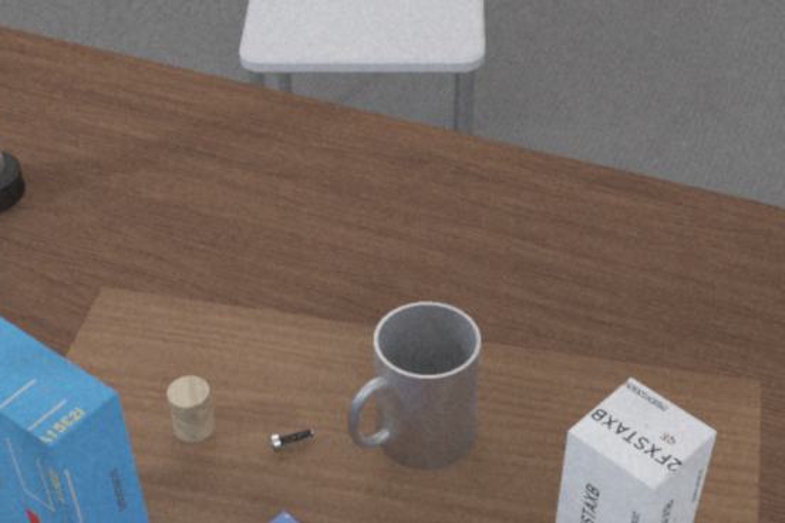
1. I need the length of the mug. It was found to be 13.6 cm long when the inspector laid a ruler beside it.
13.6 cm.
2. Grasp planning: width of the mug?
Approximately 9 cm.
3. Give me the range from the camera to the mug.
Approximately 101.2 cm.
